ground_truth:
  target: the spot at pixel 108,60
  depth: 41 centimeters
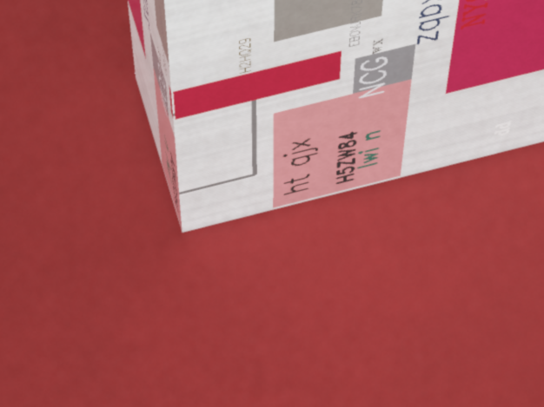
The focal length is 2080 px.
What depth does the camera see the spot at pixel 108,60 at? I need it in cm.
41 centimeters.
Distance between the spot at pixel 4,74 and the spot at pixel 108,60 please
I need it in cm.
About 2 centimeters.
